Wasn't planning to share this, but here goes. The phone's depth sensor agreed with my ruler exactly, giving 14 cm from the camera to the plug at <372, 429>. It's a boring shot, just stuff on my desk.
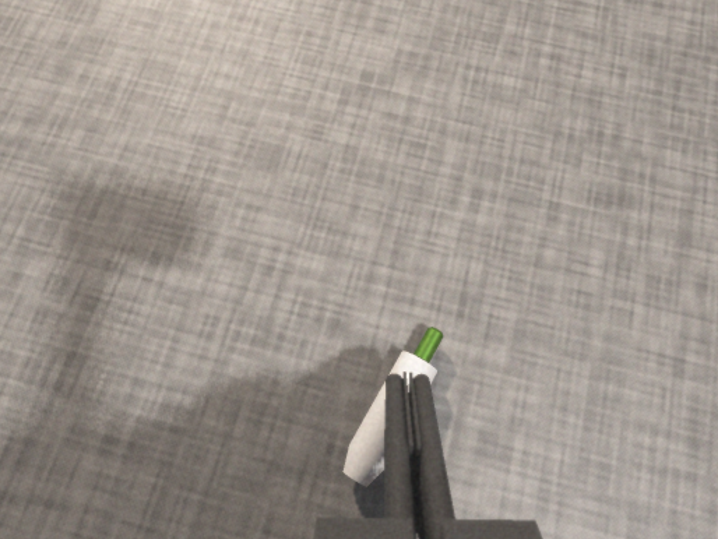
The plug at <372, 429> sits 14 cm from the camera.
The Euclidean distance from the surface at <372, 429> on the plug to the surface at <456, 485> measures 3 cm.
